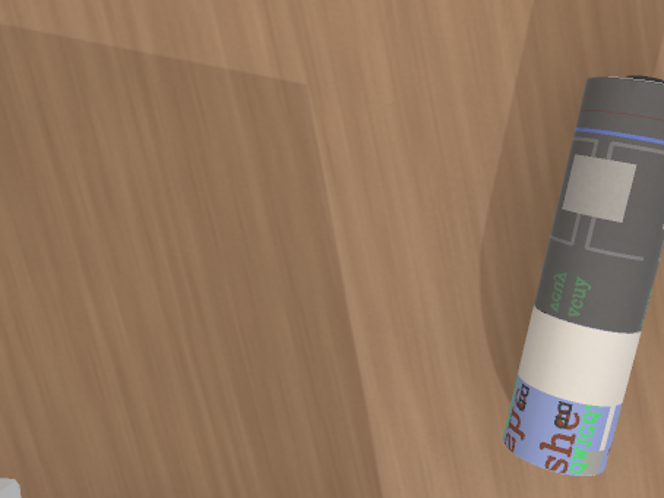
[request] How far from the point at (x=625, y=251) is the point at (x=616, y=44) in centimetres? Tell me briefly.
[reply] Approximately 3.8 centimetres.
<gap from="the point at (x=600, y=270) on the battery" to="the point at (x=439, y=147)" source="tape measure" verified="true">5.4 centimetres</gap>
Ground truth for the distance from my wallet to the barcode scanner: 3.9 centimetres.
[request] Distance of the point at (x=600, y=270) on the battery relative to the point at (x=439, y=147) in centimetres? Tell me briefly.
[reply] From what you told me, 5.4 centimetres.
